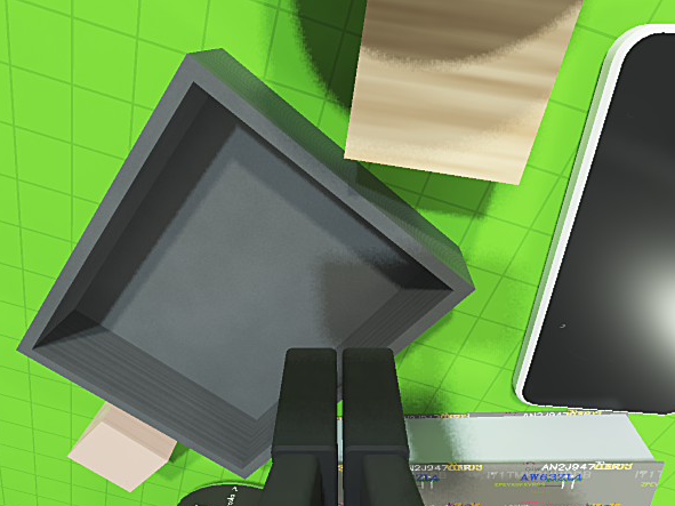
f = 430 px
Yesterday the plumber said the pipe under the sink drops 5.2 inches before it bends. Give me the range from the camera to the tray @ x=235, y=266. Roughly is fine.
about 7 inches
